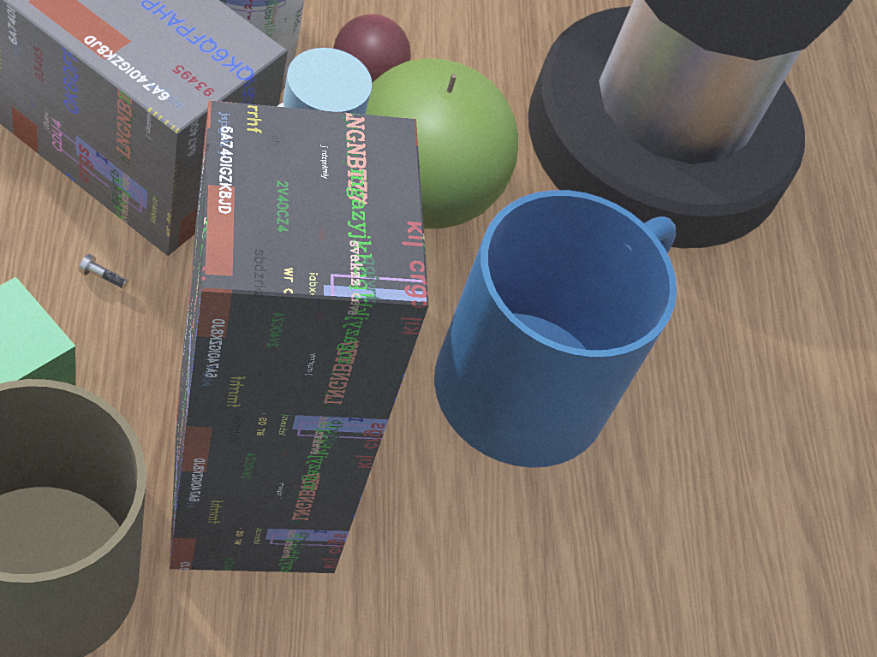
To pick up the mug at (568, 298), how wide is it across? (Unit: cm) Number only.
7.9
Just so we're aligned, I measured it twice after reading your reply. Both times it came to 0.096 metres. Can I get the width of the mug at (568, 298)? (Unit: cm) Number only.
9.6
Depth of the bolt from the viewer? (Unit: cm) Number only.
77.6
